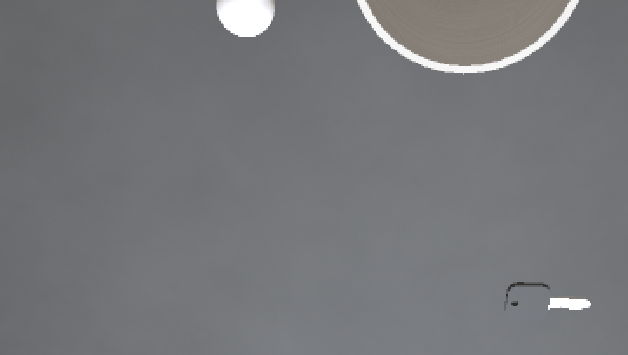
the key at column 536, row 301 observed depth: 49.1 centimetres
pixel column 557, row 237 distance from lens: 47.4 centimetres
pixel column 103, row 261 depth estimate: 50.8 centimetres
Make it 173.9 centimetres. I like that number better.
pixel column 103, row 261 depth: 50.8 centimetres
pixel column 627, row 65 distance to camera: 42.5 centimetres
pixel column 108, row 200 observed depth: 48.8 centimetres
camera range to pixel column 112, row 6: 43.6 centimetres
